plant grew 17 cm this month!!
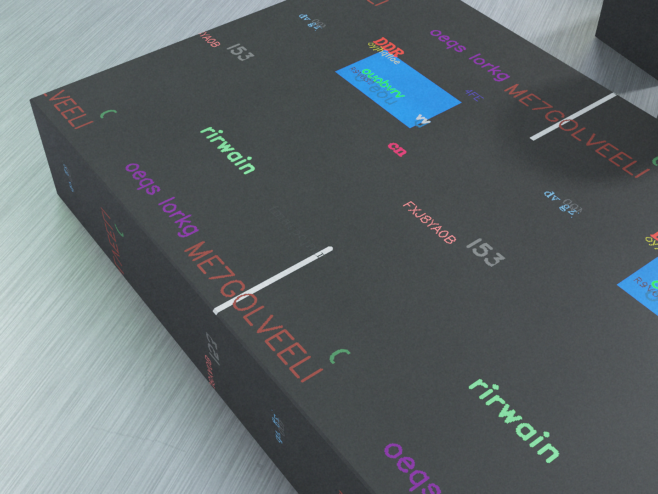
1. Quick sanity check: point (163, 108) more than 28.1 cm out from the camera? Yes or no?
yes
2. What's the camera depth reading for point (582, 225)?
I'd say 31.4 cm.
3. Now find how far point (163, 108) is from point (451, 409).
I get 17.8 cm.
